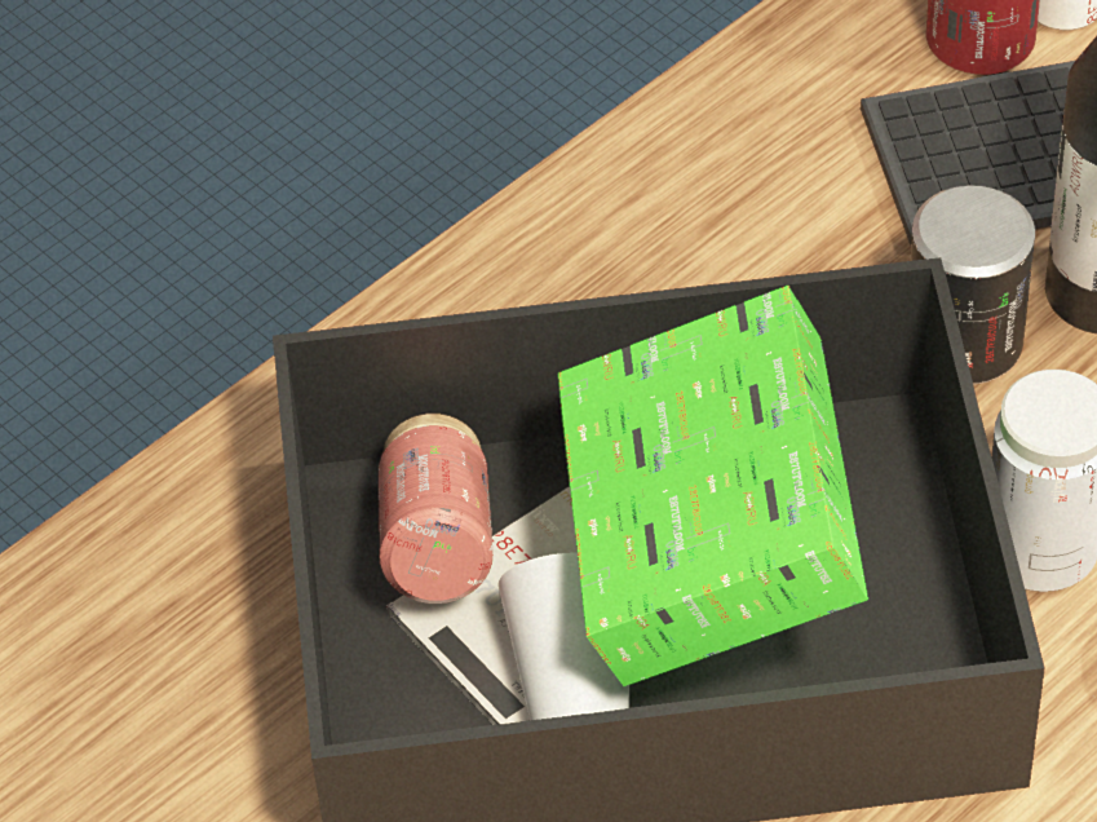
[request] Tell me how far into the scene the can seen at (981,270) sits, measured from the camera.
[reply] 2.08 m
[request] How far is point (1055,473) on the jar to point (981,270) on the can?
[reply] 0.16 m
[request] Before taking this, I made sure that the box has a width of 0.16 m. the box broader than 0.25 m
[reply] Nope
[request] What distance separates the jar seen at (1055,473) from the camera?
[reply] 2.03 m
